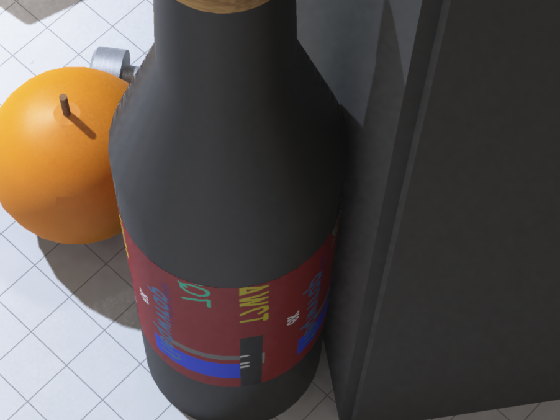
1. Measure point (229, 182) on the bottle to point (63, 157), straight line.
approx. 135 millimeters
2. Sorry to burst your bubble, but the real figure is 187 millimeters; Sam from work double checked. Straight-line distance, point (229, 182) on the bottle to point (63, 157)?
187 millimeters
